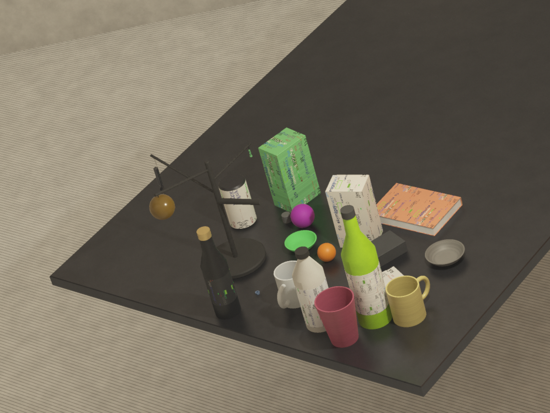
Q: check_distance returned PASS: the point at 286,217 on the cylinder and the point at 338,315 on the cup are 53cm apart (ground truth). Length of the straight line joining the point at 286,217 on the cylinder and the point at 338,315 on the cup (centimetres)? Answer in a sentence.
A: The distance from the point at 286,217 on the cylinder to the point at 338,315 on the cup is 53cm.
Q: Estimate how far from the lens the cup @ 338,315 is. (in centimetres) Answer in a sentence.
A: Relative to the camera, the cup @ 338,315 sits at a depth of 452cm.
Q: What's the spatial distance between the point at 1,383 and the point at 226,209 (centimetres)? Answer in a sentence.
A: Going straight from the point at 1,383 to the point at 226,209 covers 125cm.
